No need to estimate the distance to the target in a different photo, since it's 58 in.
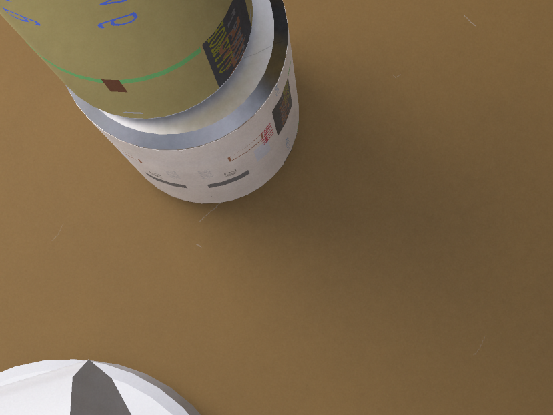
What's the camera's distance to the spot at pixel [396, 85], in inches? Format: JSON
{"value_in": 16.9}
